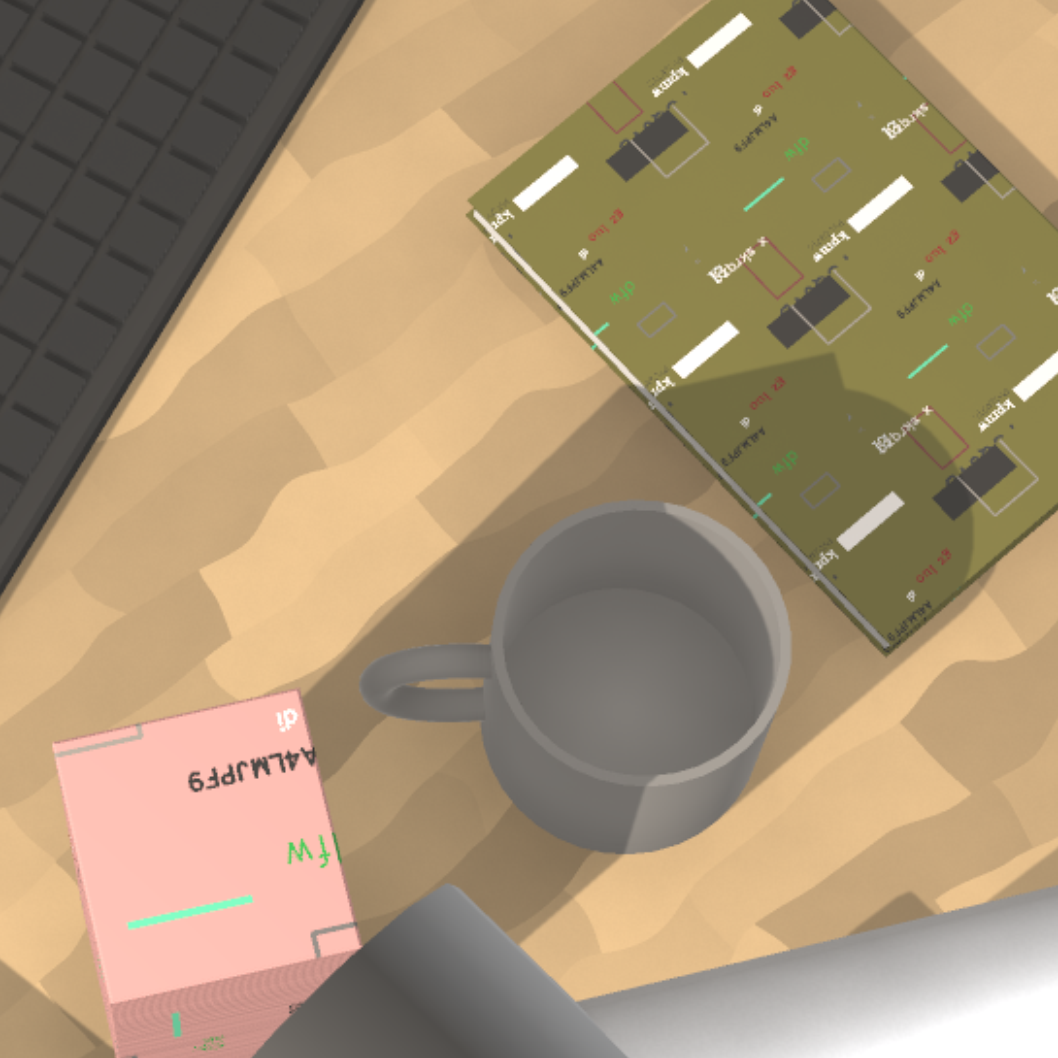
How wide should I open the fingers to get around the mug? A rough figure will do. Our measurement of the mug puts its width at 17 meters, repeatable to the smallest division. It looks closer to 0.1 meters, so I'd double-check that 17 meters.
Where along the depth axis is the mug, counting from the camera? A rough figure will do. Looks like 1.4 meters.
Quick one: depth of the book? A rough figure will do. 1.4 meters from the camera.
